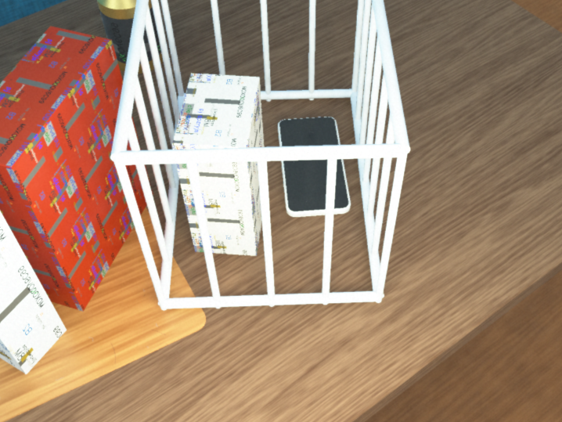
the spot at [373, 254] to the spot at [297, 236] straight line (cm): 8.6
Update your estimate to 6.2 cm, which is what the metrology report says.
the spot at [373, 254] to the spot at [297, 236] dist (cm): 6.2
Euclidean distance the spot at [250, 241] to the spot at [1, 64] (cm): 32.4
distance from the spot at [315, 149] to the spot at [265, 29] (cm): 22.6
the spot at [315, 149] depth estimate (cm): 37.1
